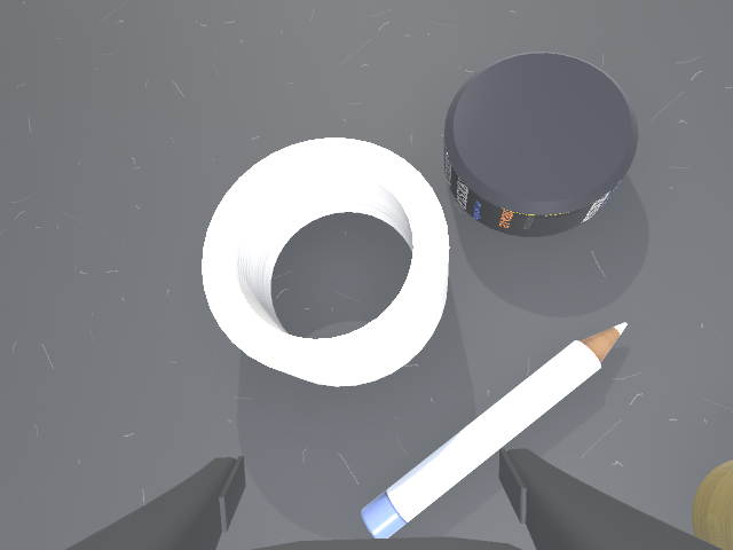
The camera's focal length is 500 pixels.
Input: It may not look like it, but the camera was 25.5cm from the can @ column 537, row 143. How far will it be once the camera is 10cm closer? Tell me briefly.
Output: That comes to 15.5cm.
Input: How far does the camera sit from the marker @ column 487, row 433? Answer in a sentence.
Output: The distance from the camera to the marker @ column 487, row 433 is 23.9cm.
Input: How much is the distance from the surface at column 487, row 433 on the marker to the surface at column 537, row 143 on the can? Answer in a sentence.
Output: The distance from the surface at column 487, row 433 on the marker to the surface at column 537, row 143 on the can is 14.7cm.
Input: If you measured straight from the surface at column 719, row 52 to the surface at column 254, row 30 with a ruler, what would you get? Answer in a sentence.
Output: A string stretched from the surface at column 719, row 52 to the surface at column 254, row 30 would measure 30cm.
